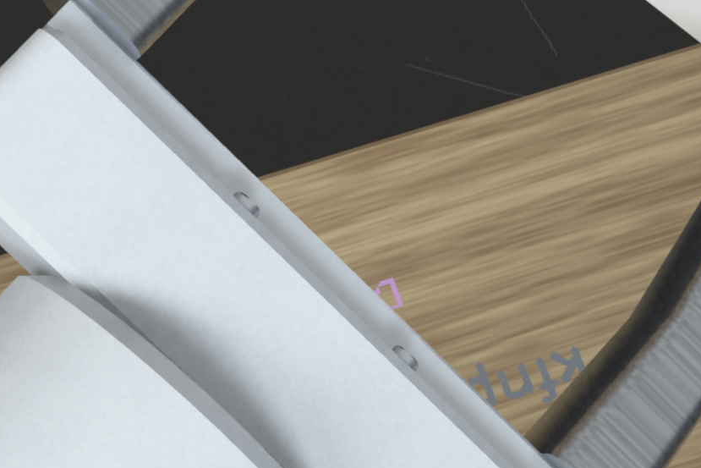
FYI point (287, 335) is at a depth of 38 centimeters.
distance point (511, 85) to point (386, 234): 66 centimeters.
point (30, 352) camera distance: 37 centimeters.
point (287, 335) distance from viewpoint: 38 centimeters.
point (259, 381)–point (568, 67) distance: 92 centimeters.
